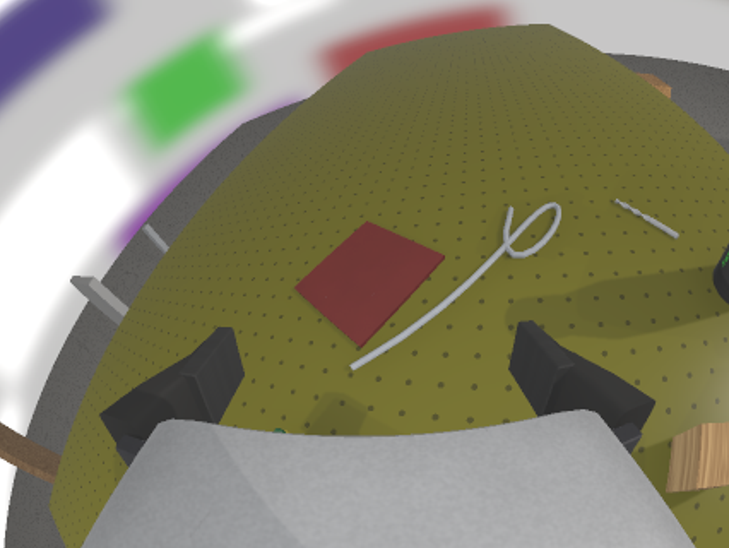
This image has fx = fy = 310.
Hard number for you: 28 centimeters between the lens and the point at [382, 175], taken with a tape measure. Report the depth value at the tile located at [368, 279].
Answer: about 19.6 centimeters
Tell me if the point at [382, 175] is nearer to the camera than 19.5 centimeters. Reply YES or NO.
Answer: NO
